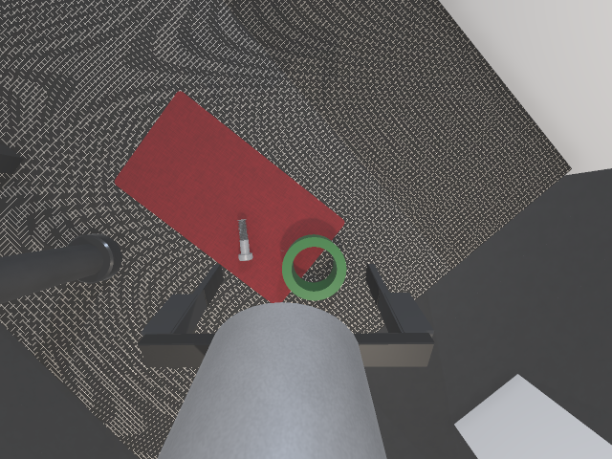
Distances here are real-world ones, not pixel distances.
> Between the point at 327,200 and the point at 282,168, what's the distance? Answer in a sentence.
From the point at 327,200 to the point at 282,168 it is 0.101 meters.
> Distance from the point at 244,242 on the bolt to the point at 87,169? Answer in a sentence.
Taking depth into account, the point at 244,242 on the bolt and the point at 87,169 are 0.323 meters apart.
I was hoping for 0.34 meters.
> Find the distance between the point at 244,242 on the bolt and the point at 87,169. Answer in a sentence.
The direct distance between the point at 244,242 on the bolt and the point at 87,169 works out to 0.323 meters.
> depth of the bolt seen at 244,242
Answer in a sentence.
The bolt seen at 244,242 has a depth from the camera of 0.39 meters.
